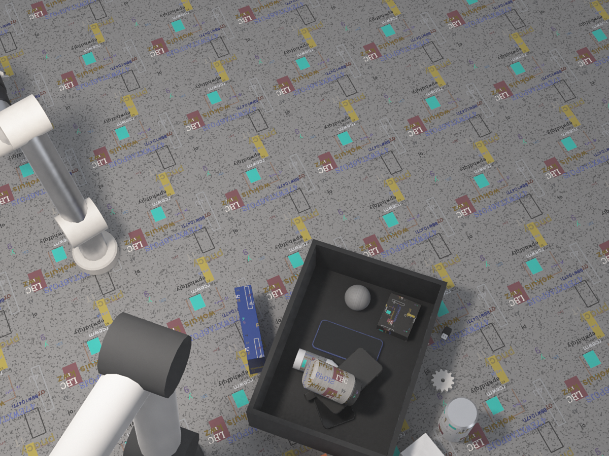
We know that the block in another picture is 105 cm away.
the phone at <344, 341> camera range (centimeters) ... 203
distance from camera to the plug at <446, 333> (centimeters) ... 204
